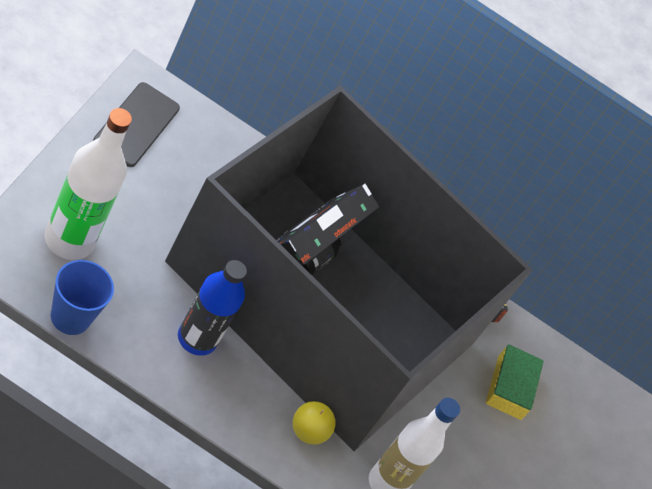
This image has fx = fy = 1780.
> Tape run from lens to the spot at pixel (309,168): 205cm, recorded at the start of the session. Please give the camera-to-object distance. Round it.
205cm
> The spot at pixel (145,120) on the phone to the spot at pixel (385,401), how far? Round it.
46cm
